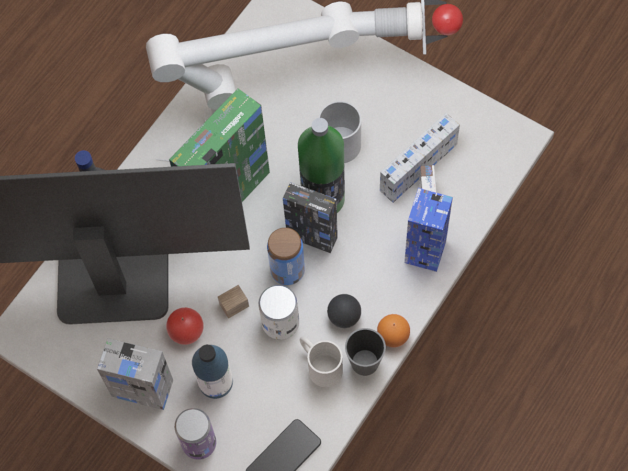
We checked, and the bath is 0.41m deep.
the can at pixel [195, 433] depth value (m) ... 2.49
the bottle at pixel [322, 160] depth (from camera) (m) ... 2.58
